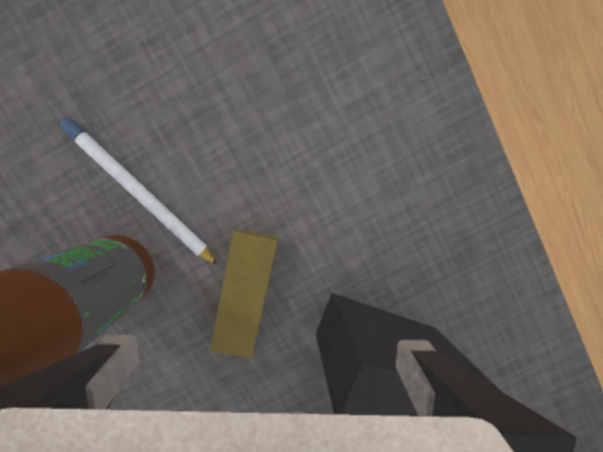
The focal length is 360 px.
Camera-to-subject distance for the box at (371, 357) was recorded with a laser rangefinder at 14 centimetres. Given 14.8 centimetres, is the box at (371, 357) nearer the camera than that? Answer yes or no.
yes
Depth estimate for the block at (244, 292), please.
20 centimetres
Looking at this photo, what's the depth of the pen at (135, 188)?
19.4 centimetres
